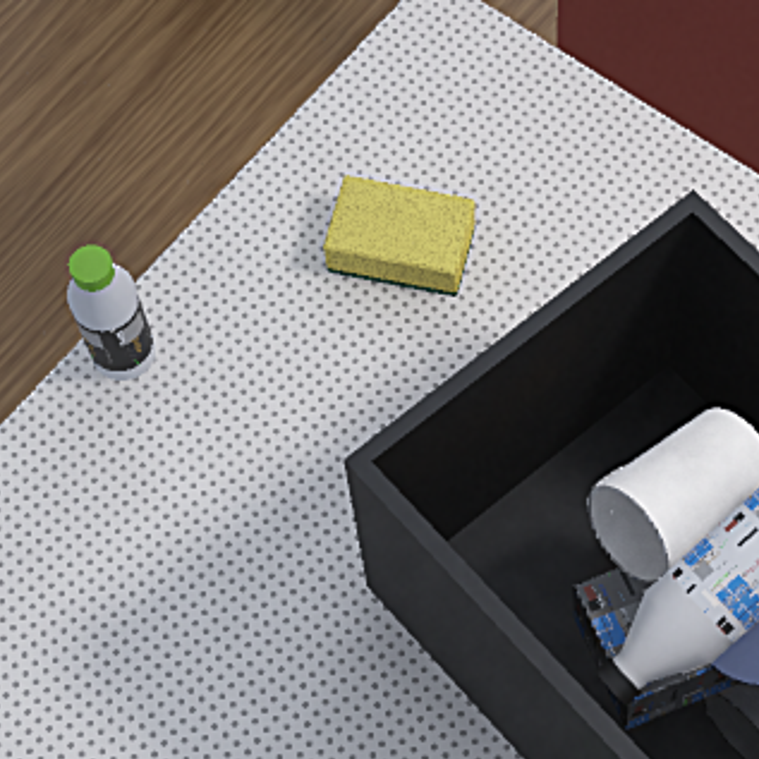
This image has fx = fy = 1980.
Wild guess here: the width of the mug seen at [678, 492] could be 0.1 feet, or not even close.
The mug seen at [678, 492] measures 0.2 feet across.
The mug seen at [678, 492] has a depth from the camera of 4.1 feet.
